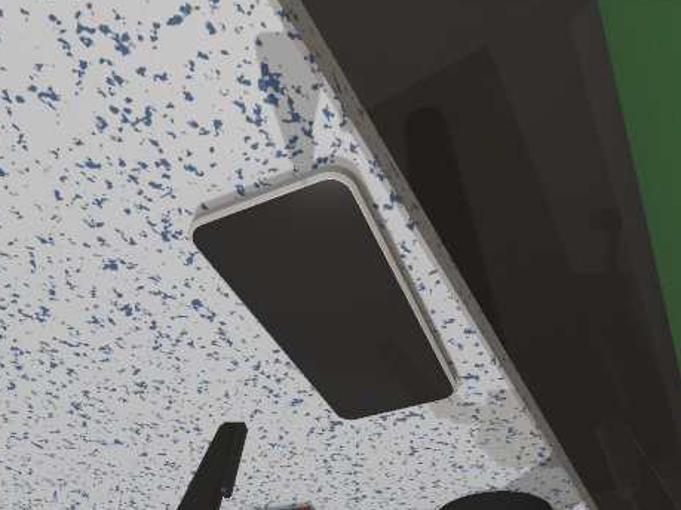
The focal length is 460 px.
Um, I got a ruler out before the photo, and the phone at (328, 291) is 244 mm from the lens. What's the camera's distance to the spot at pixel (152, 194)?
~227 mm
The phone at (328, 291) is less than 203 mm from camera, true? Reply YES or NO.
NO
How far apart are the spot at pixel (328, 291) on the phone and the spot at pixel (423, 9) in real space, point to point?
~931 mm
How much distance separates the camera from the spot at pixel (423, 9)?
~977 mm
